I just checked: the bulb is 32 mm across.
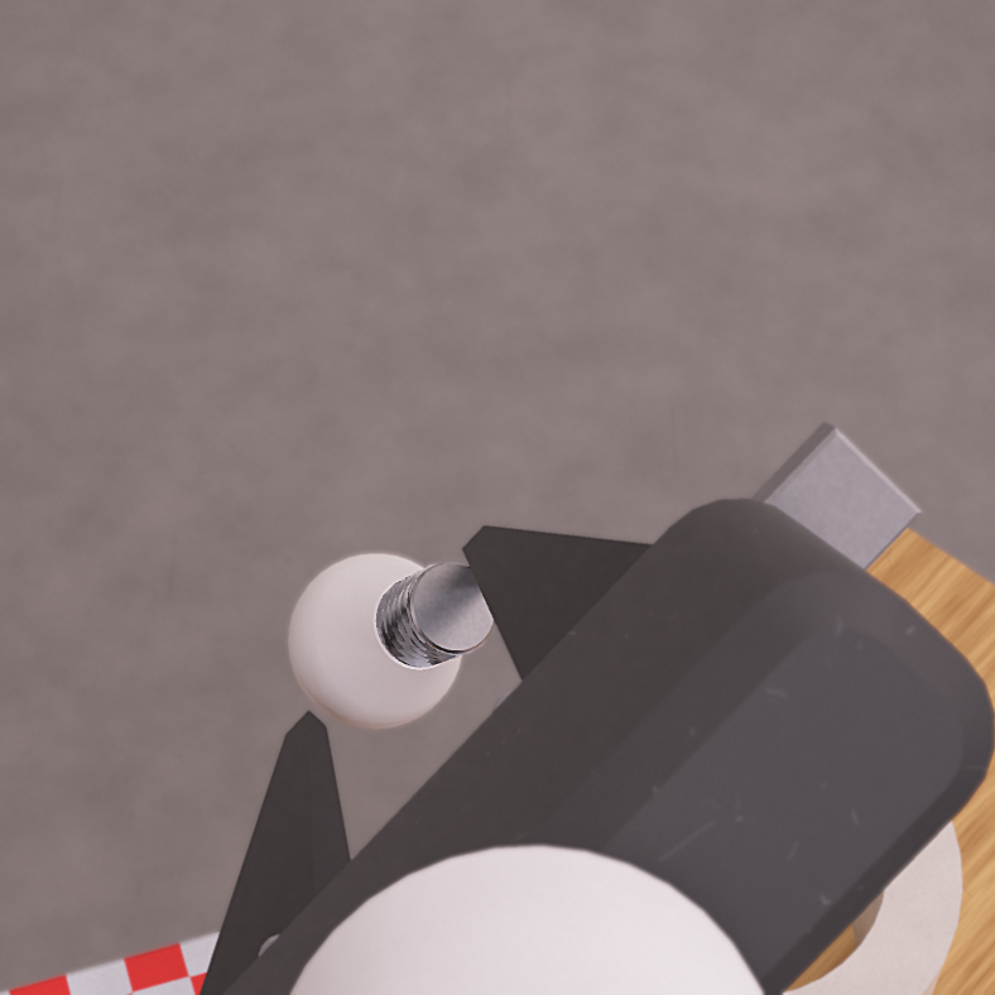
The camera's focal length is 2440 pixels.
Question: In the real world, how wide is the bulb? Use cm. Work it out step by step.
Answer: Actual size = 3.2 cm (as stated)
No estimate is needed, so the answer is 3.2 cm.
